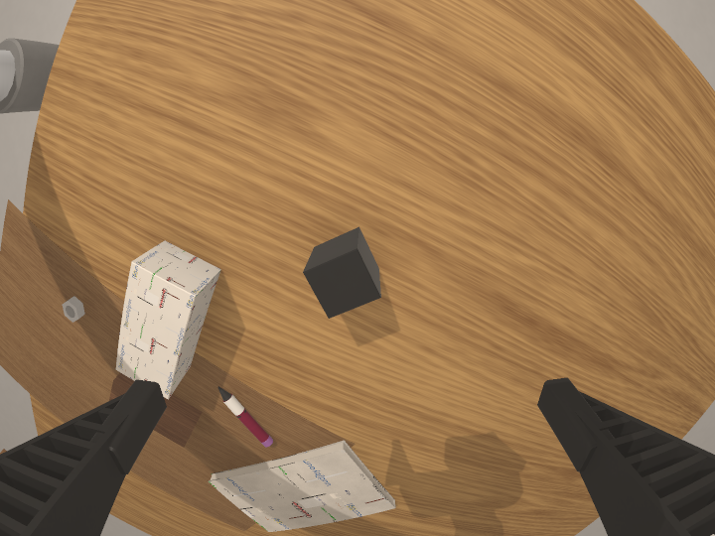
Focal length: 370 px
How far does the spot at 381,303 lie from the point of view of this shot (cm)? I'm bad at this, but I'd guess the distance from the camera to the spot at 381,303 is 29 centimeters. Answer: 33.9 centimeters
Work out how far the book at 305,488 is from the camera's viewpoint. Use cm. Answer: 42.4 centimeters
